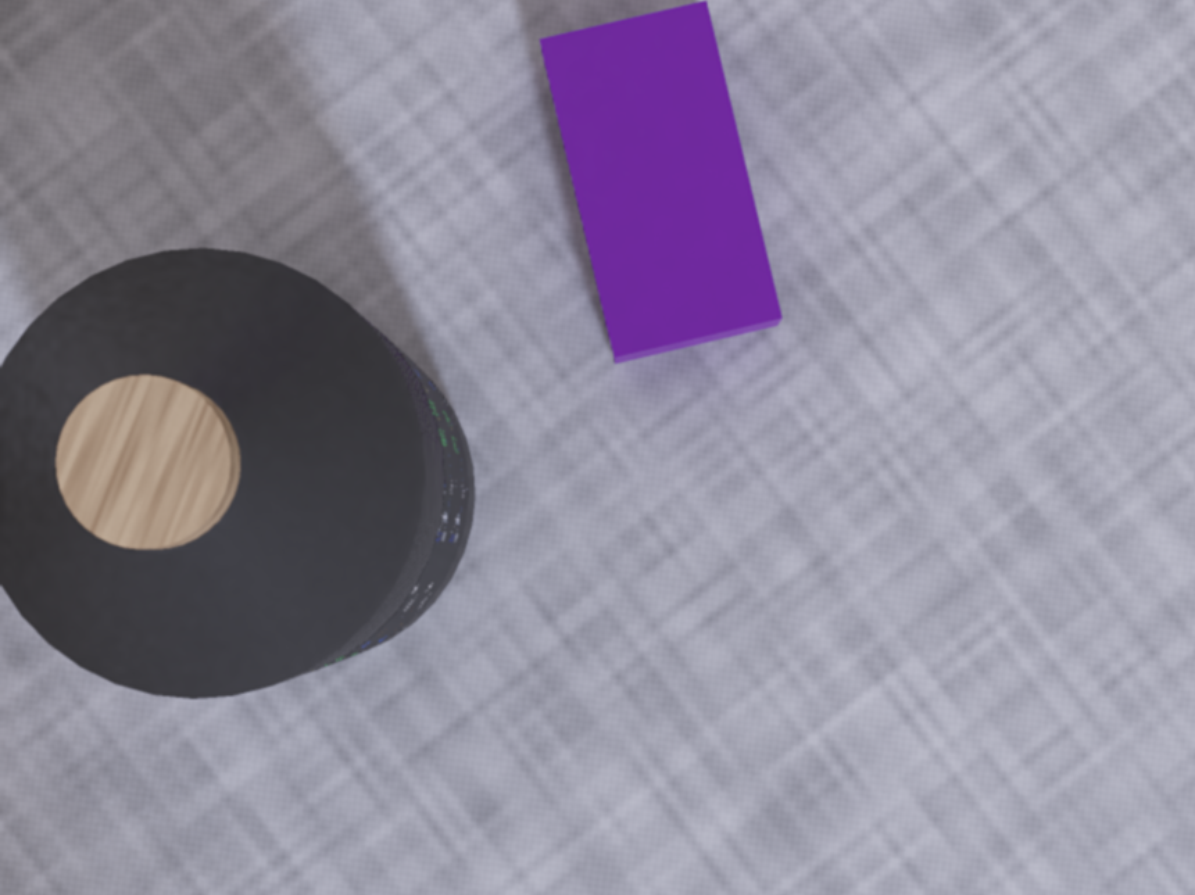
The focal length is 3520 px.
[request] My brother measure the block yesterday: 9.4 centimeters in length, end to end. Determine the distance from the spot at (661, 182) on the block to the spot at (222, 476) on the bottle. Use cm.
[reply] 33.6 centimeters.
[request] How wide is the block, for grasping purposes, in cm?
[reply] 4.9 centimeters.
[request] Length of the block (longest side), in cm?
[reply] 9.4 centimeters.
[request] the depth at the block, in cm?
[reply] 99.3 centimeters.
